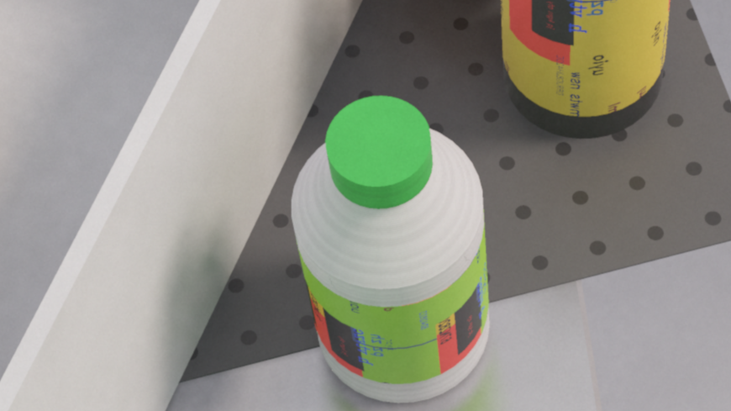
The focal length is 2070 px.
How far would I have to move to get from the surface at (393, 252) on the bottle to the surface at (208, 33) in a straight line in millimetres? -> 86 millimetres.
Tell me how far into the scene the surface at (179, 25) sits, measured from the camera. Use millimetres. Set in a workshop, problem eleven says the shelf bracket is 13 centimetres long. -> 754 millimetres.
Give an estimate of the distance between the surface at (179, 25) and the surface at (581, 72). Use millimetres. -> 157 millimetres.
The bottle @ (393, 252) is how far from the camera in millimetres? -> 600 millimetres.
